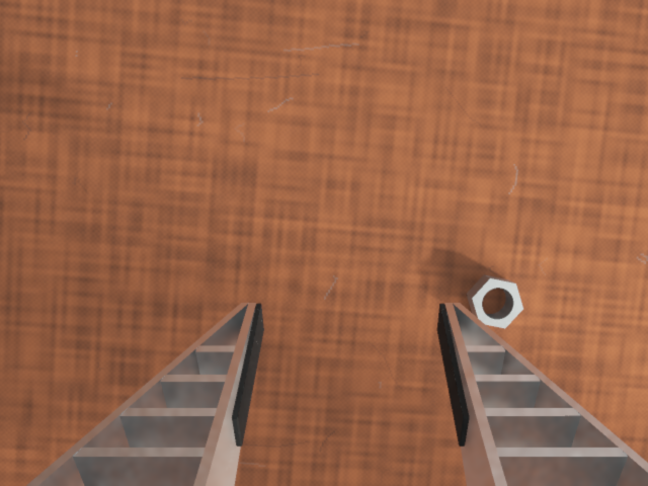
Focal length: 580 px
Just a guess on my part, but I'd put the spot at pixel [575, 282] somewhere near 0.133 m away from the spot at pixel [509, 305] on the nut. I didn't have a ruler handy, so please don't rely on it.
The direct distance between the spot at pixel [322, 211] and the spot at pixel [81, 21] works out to 0.081 m.
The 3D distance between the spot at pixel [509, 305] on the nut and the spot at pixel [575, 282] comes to 0.022 m.
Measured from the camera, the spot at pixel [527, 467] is 0.085 m away.
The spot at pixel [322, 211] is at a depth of 0.162 m.
